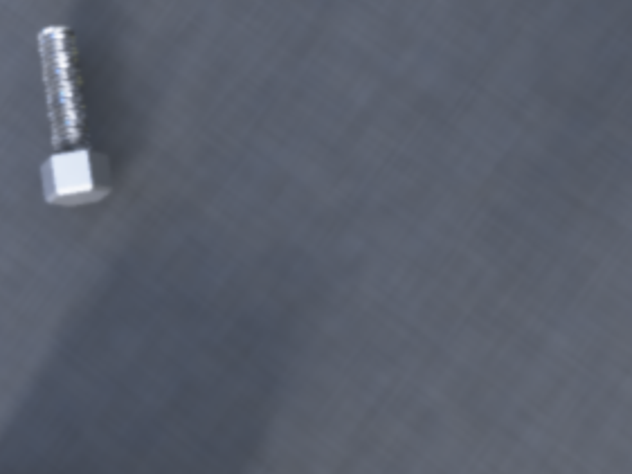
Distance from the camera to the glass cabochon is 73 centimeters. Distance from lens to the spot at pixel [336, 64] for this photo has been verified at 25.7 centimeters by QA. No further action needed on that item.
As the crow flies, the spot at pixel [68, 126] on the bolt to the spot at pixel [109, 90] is 1.5 centimeters.
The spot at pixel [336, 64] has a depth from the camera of 25.7 centimeters.
